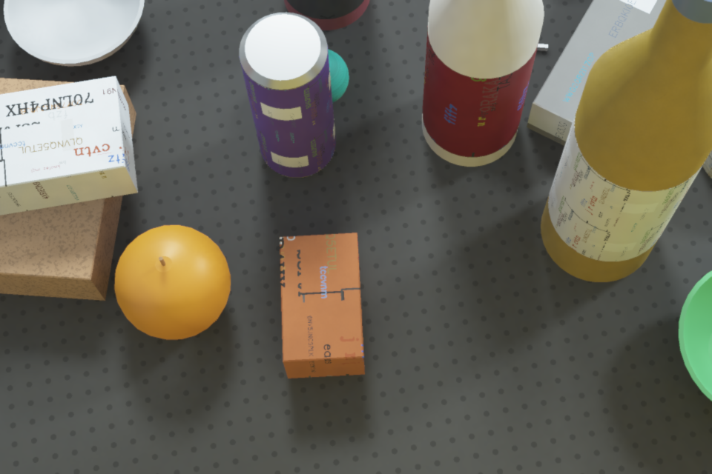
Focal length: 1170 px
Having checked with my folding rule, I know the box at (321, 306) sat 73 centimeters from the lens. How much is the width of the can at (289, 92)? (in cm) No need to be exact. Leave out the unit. 5
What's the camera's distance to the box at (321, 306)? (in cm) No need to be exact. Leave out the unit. 73
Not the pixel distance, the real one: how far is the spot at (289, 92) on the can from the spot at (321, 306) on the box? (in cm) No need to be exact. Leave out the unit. 14
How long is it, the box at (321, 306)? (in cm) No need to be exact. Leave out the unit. 9
